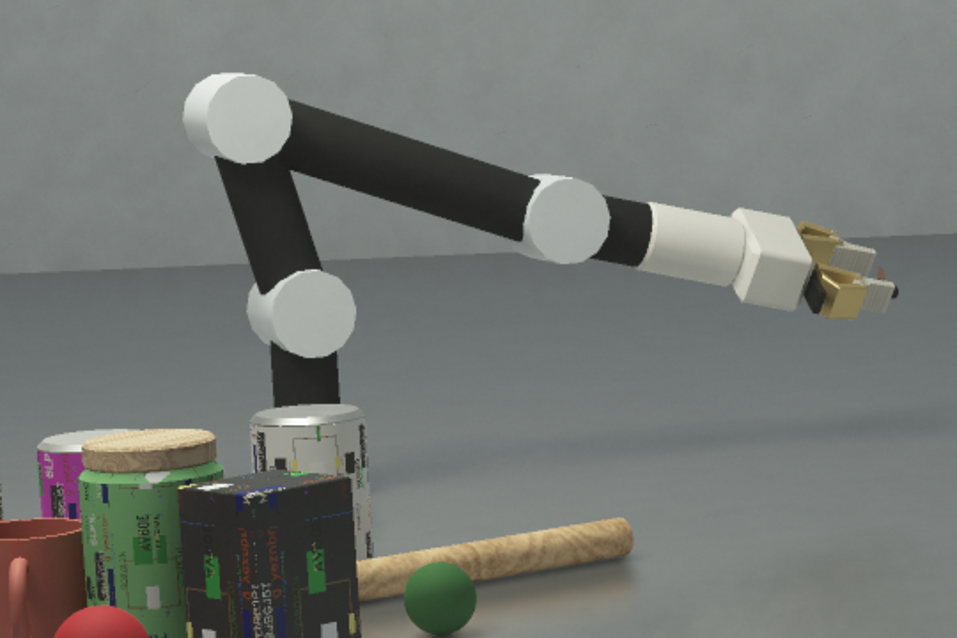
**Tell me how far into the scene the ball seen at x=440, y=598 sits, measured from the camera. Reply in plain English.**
Looks like 2.2 m.

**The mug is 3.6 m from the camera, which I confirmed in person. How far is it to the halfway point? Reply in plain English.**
Going by the figure you gave, it's 1.8 m.

